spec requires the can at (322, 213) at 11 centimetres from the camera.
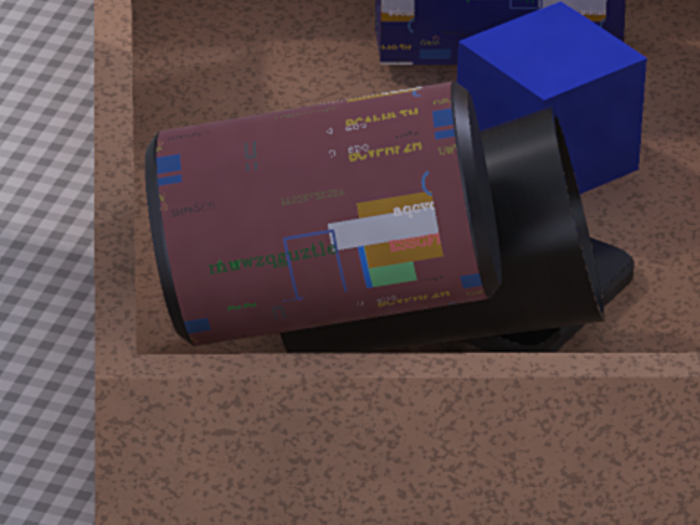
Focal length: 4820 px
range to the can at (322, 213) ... 159 centimetres.
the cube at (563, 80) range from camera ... 178 centimetres.
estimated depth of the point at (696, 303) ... 175 centimetres.
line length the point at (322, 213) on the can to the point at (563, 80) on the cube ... 21 centimetres.
